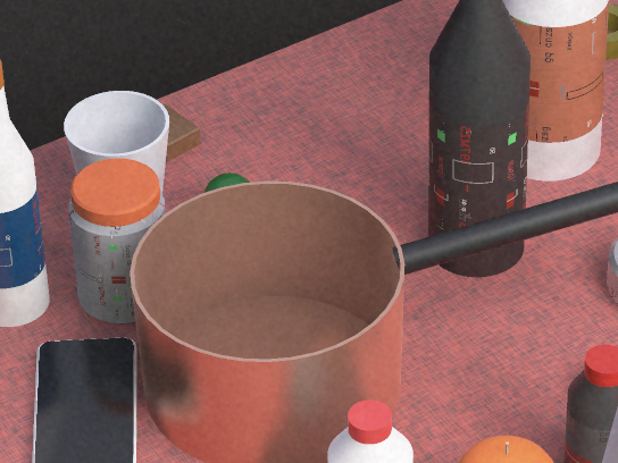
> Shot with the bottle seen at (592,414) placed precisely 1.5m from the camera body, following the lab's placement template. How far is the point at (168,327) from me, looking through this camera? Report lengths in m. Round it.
1.6
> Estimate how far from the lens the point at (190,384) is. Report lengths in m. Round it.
1.5
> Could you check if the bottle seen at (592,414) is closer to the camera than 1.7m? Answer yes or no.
Yes.
